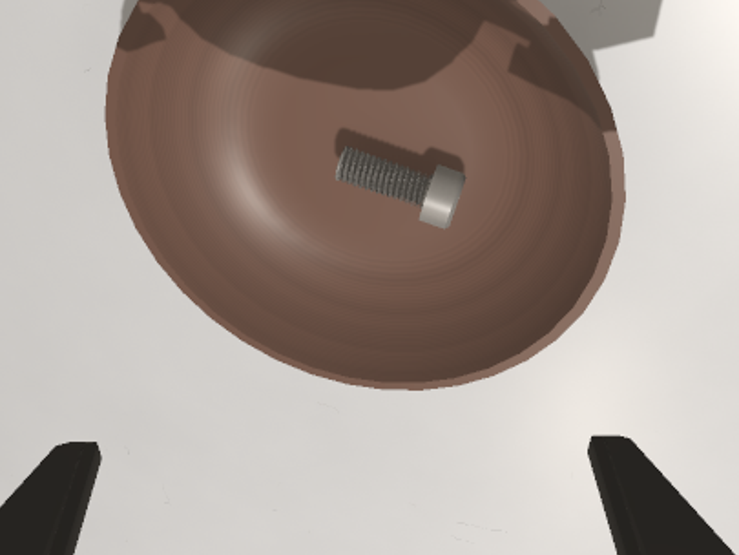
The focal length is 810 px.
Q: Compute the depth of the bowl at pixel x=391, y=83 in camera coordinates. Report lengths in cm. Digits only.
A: 20.9
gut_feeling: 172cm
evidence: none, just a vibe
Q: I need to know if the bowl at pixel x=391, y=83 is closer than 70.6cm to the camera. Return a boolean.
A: true
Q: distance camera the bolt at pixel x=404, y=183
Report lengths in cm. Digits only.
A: 21.3
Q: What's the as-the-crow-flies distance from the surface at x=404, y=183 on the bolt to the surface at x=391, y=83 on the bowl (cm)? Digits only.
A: 2.6
